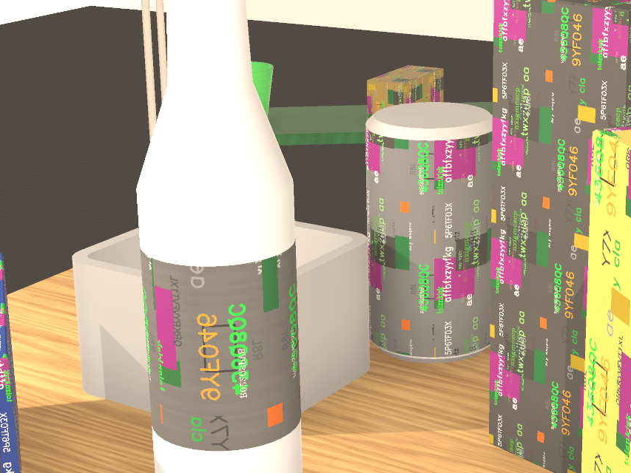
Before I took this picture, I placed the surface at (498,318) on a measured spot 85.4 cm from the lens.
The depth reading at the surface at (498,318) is 85.4 cm.
